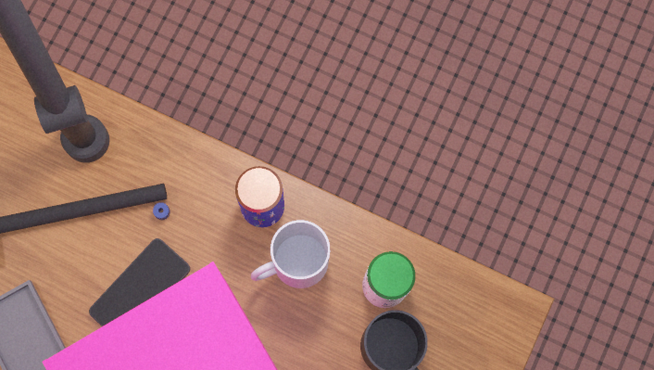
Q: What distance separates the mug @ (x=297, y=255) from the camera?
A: 144.8 cm
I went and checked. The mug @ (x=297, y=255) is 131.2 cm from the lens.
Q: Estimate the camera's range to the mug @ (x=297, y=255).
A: 131.2 cm
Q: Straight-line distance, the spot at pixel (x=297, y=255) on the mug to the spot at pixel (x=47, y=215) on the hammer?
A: 33.9 cm
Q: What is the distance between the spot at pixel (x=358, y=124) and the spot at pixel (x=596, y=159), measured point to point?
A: 52.3 cm
